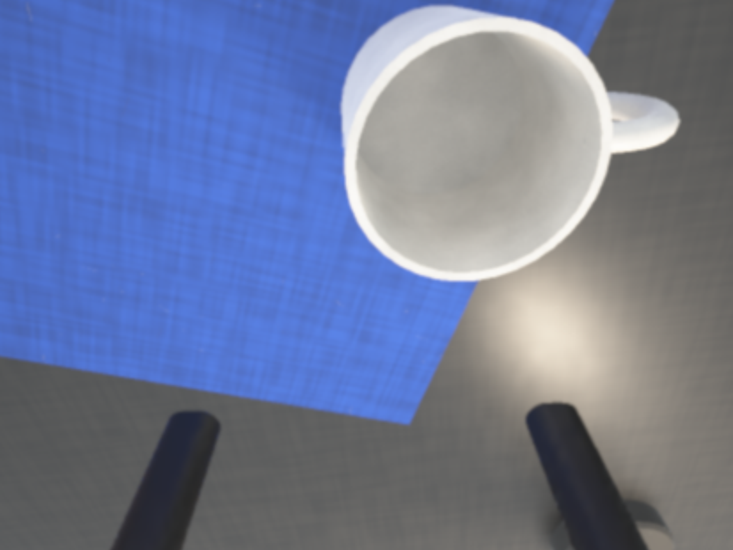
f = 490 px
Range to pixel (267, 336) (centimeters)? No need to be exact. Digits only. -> 27
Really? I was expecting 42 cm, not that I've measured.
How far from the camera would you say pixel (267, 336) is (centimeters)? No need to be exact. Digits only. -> 27
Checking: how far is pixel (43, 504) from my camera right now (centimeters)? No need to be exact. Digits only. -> 34
